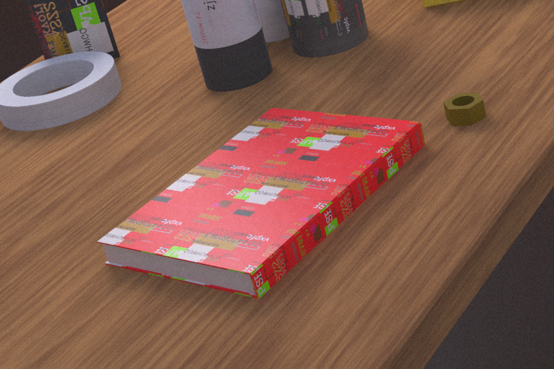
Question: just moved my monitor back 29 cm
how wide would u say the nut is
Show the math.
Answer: Depth ≈ 84.9 cm
Edge pixels: (445, 112), (483, 105)
Span in the image = √((483 − 445)² + (112 − 105)²) = 39 px
Focal length ≈ 1200 px
Real span = depth × span in the image / focal length = 84.9 × 39 / 1200 = 2.8 cm
